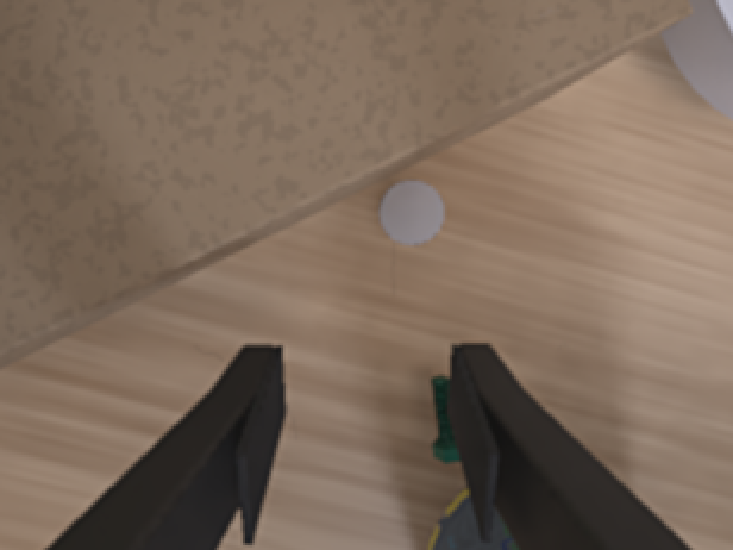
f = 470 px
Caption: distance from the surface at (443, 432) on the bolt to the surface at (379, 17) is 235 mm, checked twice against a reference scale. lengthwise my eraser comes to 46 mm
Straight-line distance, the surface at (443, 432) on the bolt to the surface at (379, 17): 235 mm.
